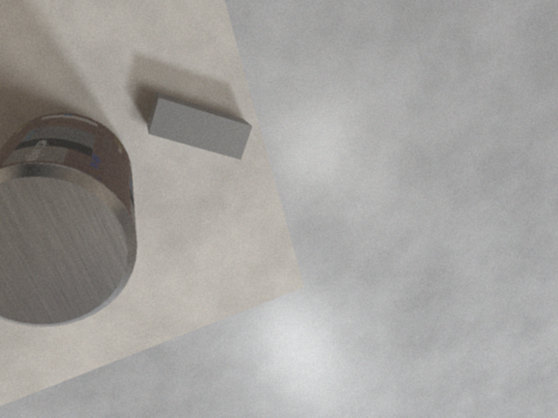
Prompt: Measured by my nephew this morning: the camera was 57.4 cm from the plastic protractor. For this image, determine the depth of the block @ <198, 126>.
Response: Measured from the camera, the block @ <198, 126> is 27.4 cm away.

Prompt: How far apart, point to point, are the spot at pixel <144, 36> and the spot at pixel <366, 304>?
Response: Going straight from the spot at pixel <144, 36> to the spot at pixel <366, 304> covers 25.9 cm.

